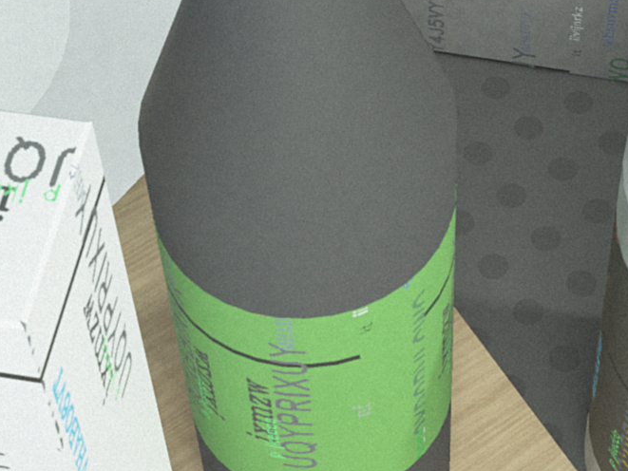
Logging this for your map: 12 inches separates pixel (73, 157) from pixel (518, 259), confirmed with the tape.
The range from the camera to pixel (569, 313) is 27.3 inches.
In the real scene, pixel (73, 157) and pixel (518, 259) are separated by 12 inches, point to point.
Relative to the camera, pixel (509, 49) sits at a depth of 29.4 inches.
